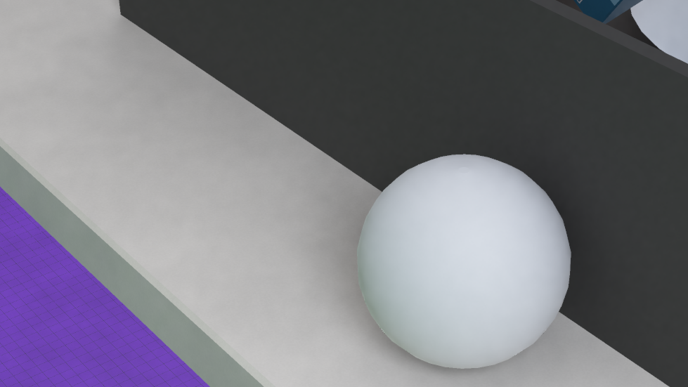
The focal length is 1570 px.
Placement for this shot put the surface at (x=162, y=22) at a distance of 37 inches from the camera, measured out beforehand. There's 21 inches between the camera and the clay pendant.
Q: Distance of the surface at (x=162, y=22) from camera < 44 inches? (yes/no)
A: Yes.
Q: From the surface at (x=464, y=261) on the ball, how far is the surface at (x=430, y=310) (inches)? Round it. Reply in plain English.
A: It comes to 1 inch.
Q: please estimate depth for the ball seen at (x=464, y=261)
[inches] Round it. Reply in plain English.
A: The depth is 24 inches.
